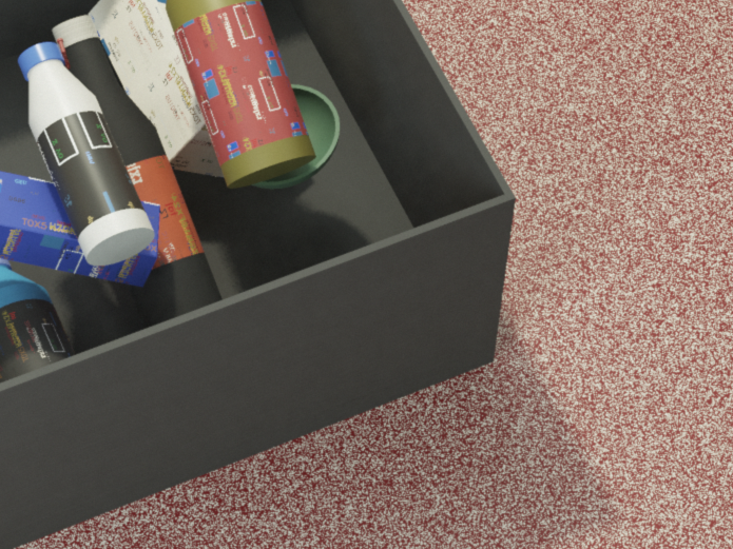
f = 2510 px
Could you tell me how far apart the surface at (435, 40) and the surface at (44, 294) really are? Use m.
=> 0.39m
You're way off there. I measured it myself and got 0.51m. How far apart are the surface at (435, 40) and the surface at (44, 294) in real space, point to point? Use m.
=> 0.51m
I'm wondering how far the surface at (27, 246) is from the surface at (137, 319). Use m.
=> 0.19m
